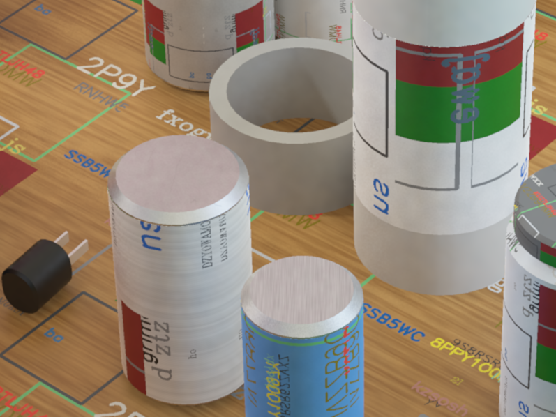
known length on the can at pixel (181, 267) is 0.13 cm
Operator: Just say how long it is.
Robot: I think there's been a mix-up: it looks like 0.13 m, not 0.13 cm.
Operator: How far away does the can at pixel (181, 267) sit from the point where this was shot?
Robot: roughly 1.2 m
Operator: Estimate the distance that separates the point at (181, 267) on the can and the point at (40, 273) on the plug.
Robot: roughly 0.13 m
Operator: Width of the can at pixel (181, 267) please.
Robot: roughly 0.07 m
